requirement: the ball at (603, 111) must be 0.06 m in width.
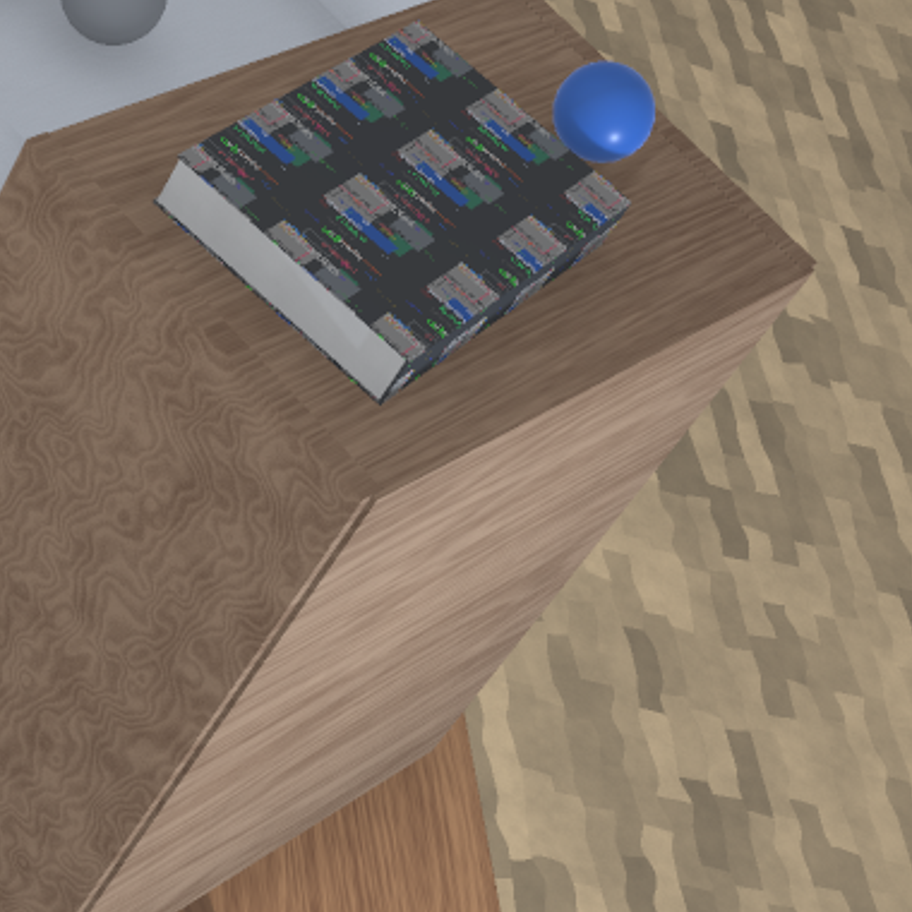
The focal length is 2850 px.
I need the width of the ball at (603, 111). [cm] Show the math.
Depth ≈ 158.2 cm
Opposite edges: (553, 111), (654, 111)
Size in pixels = 654 - 553 = 101 px
True size = depth * size in pixels / focal length = 158.2 * 101 / 2850 = 5.6 cm
